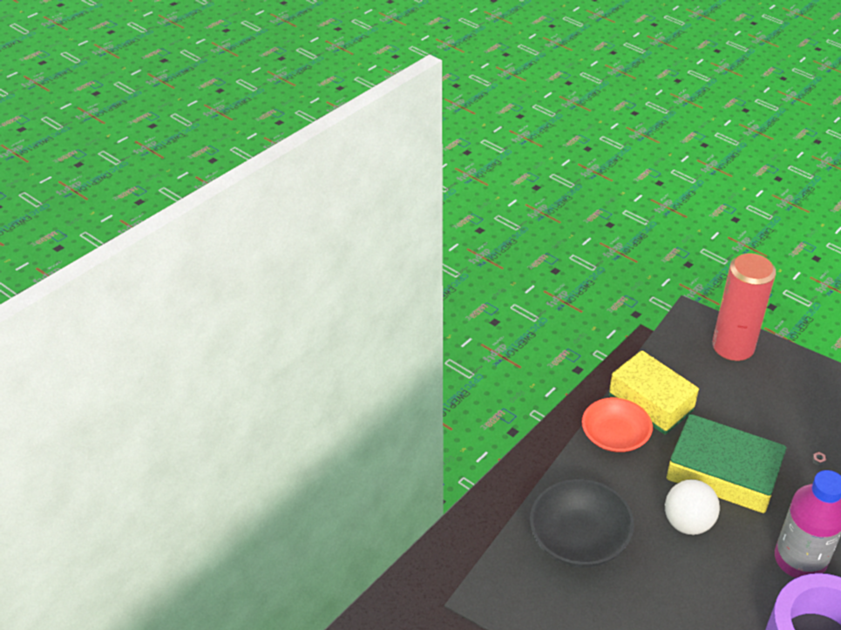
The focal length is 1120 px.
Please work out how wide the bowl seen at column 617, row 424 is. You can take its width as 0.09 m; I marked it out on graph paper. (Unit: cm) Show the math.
Actual size ≈ 9.0 cm (from the question)
There's nothing to calculate: the width is 9.0 cm.
